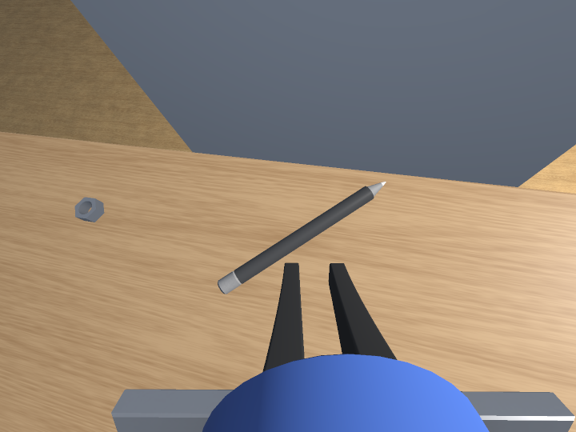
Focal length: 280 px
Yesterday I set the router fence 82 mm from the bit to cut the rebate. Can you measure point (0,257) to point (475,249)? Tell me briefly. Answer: A straight line from point (0,257) to point (475,249) would be 329 mm long.
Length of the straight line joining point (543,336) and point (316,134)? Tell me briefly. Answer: Point (543,336) and point (316,134) are 593 mm apart.
